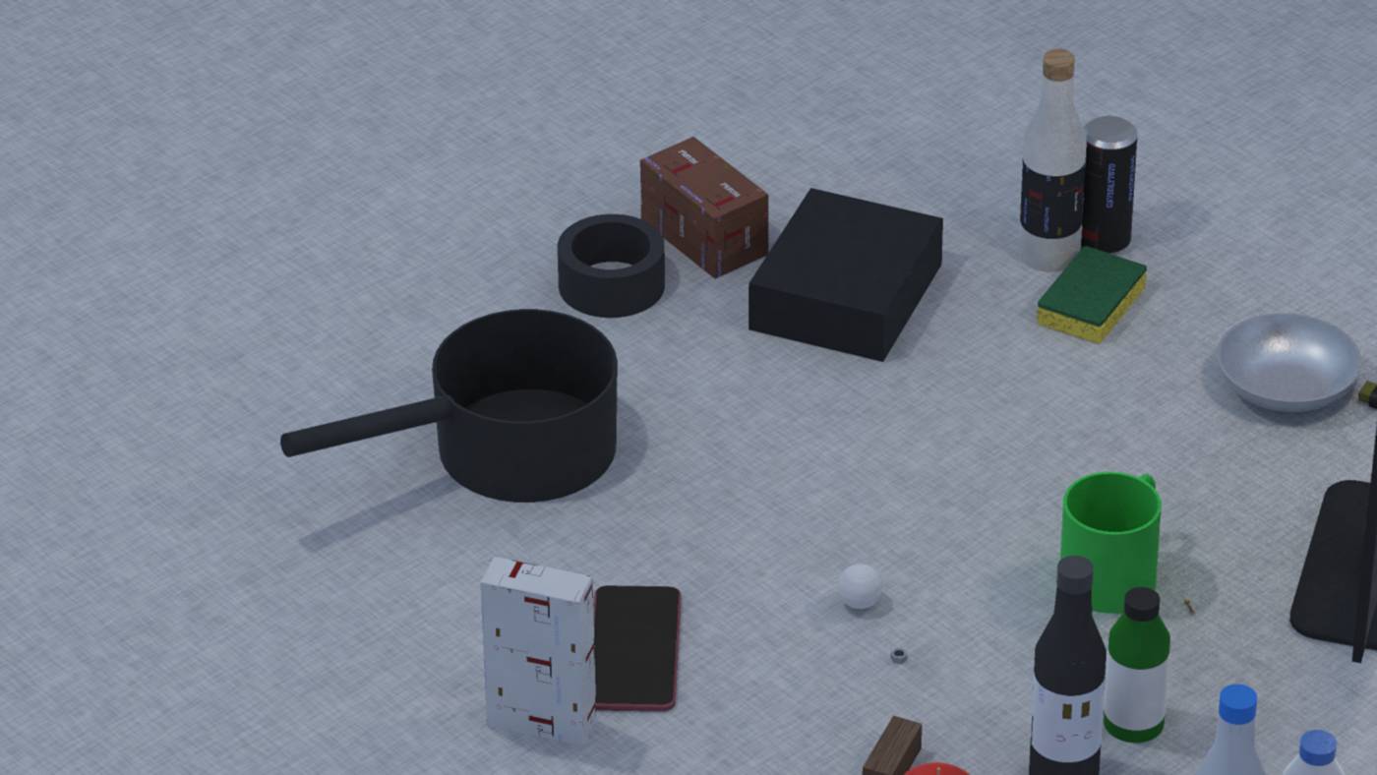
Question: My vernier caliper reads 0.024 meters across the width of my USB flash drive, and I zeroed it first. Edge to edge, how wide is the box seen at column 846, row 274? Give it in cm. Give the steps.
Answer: Depth ≈ 460.8 cm
Edge pixels: (767, 255), (924, 292)
Size in pixels = √((924 - 767)² + (292 - 255)²) = 161 px
Focal length ≈ 4820 px
Physical size = depth × size in pixels / focal length = 460.8 × 161 / 4820 = 15.4 cm
